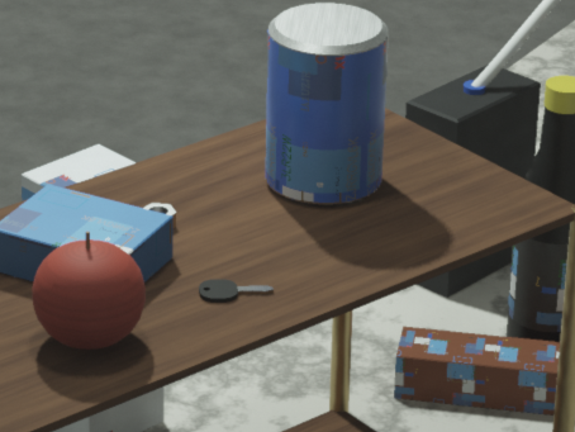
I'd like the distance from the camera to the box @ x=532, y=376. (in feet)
5.8 feet
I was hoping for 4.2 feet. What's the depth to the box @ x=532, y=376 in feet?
5.8 feet
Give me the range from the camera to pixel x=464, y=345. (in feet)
5.8 feet
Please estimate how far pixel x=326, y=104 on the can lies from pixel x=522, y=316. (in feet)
1.3 feet
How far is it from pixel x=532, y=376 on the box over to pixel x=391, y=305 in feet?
0.6 feet
